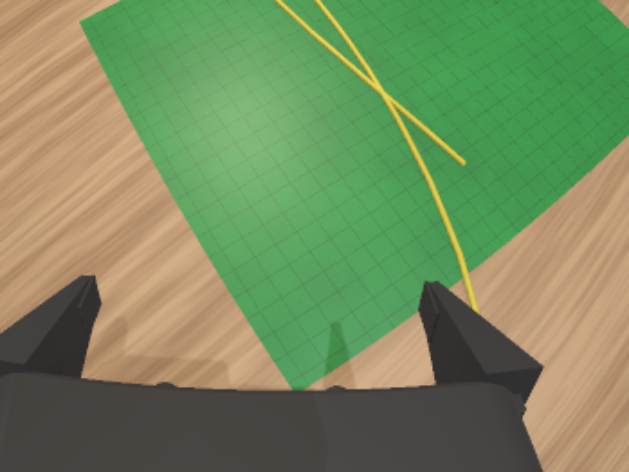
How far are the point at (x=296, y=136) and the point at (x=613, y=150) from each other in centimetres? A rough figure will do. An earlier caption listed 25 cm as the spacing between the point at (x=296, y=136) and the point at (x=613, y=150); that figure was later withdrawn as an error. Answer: ~22 cm
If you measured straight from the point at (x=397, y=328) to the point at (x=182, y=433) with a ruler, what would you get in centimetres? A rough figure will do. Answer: ~20 cm
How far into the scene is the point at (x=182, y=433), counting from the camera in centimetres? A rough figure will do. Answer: ~8 cm
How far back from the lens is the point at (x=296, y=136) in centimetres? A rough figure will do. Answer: ~30 cm
